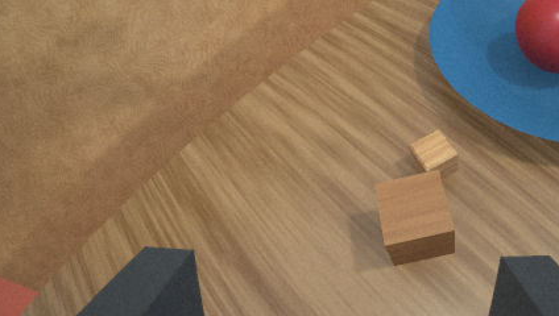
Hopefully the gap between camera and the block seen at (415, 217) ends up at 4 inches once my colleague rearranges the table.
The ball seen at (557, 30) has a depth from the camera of 7 inches.
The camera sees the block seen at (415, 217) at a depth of 7 inches.
